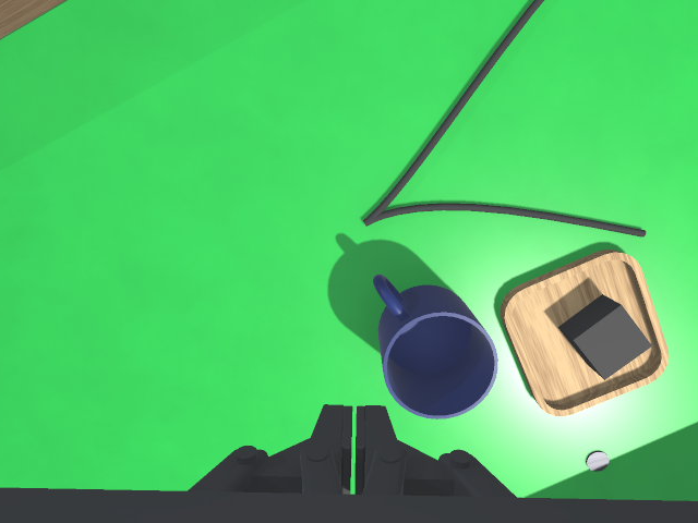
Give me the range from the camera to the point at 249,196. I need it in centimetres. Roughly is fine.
~42 cm
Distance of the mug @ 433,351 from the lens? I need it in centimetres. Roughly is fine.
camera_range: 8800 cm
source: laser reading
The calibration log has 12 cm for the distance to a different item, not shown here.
It looks closer to 45 cm, so I'd double-check that 8800 cm.
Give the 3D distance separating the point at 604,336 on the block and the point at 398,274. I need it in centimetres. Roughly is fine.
~19 cm
